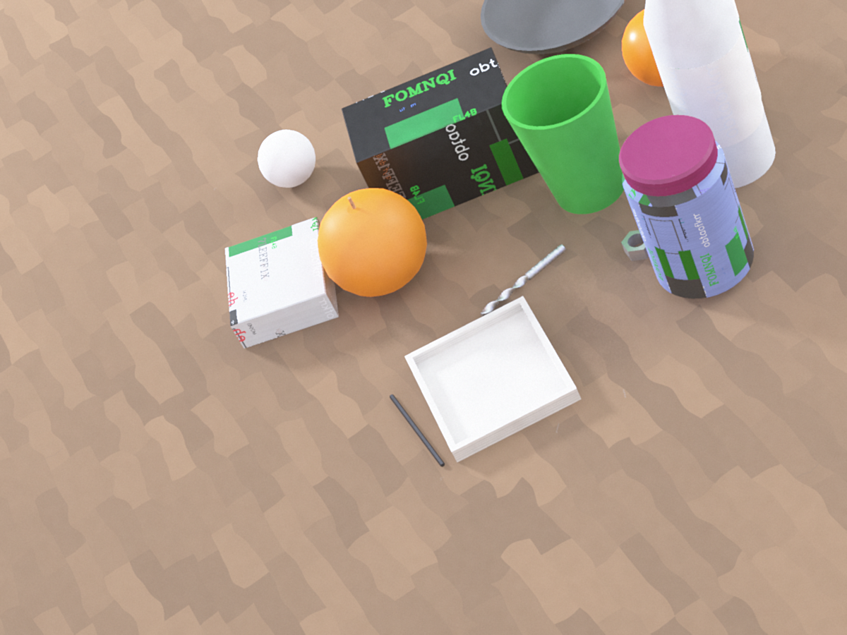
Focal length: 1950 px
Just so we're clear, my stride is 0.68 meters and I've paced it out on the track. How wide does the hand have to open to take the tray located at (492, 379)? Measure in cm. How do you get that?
Distance from the camera ≈ 130.8 cm
Edge pixels: (430, 409), (552, 347)
Apparent size = sqrt((552 - 430)^2 + (409 - 347)^2) = 137 px
Real size = distance from the camera * apparent size / focal length = 130.8 * 137 / 1950 = 9.2 cm
